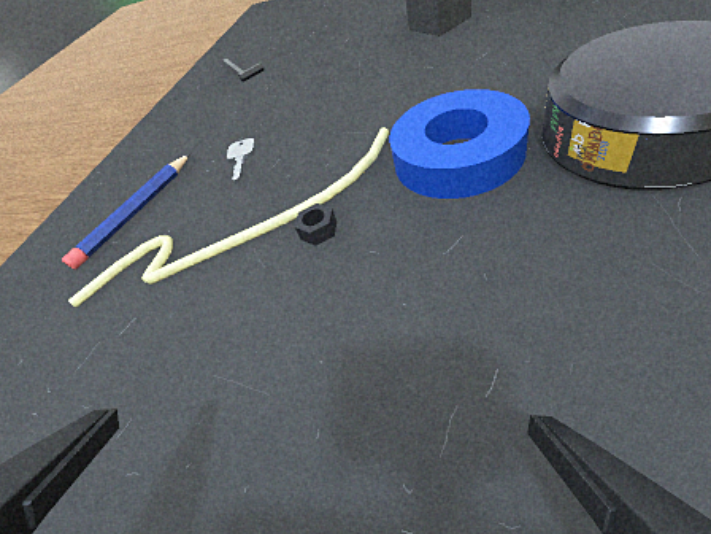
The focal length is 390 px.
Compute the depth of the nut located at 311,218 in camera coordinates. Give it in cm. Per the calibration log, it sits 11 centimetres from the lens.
11
